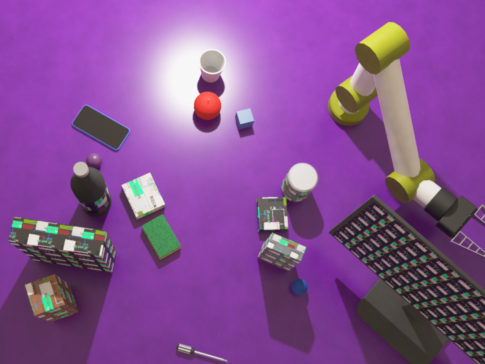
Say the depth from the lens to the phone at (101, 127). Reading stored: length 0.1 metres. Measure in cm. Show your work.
Real size ≈ 10.0 cm, as given
Edges: (77, 114), (124, 140)
Apparent size = √((124 - 77)² + (140 - 114)²) = 54 px
Focal length ≈ 650 px
Distance from the camera = focal length × real size / apparent size = 650 × 10.0 / 54 = 120.4 cm
